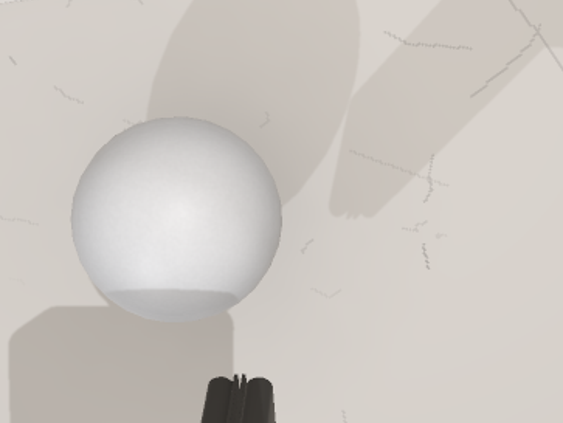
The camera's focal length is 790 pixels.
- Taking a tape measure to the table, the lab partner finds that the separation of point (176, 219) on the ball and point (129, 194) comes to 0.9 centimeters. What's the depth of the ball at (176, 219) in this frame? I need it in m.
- 0.133 meters
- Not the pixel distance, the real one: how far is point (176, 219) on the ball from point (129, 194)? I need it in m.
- 0.009 meters
